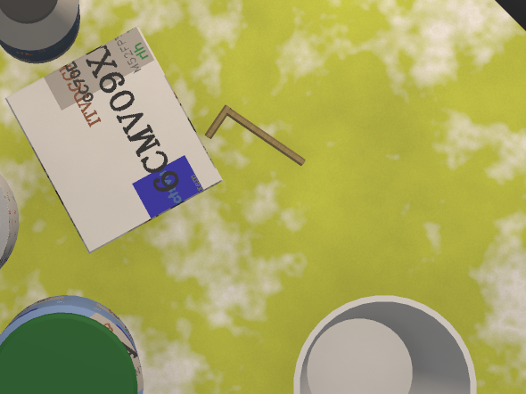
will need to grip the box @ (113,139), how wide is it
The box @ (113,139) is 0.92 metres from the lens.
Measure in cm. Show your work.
Distance from the camera ~ 92.0 cm (your figure)
Endpoints: (47, 175), (179, 103)
Apparent size = sqrt((179 - 47)**2 + (175 - 103)**2) = 150 px
Focal length ~ 1760 px
Physical size = distance from the camera * apparent size / focal length = 92.0 * 150 / 1760 = 7.8 cm
